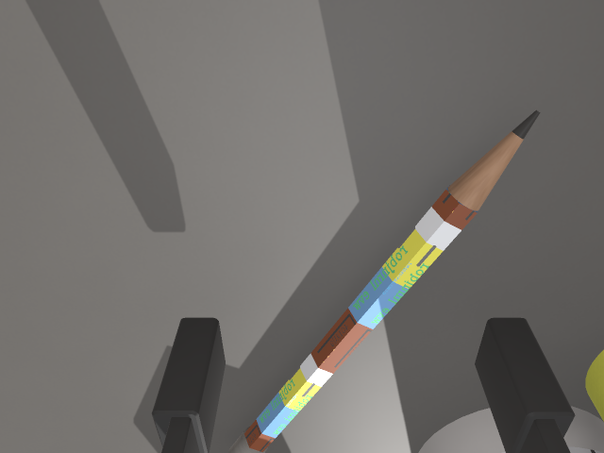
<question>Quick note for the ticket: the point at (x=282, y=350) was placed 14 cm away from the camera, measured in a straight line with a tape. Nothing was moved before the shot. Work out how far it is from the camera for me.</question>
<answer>14 cm</answer>
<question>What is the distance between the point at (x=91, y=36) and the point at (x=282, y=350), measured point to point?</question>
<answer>9.5 cm</answer>
